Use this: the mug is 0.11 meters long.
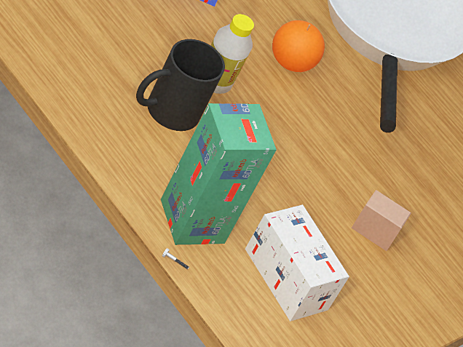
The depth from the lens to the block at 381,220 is 2.34 meters.
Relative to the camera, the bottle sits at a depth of 2.39 meters.
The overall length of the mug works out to 0.11 meters.
